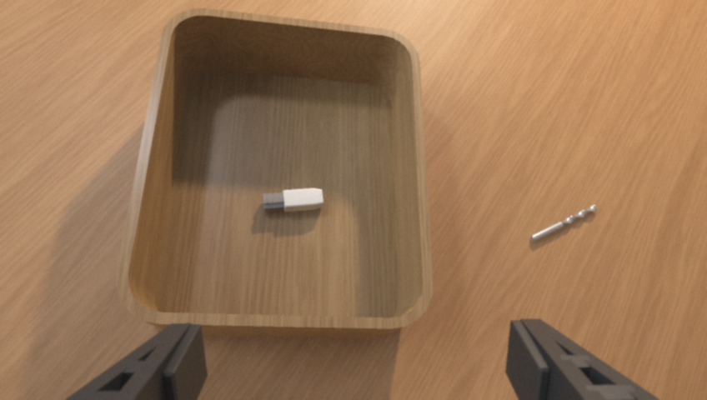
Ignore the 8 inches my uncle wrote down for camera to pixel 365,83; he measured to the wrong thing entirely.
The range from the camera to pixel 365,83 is 16 inches.
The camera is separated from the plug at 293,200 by 14 inches.
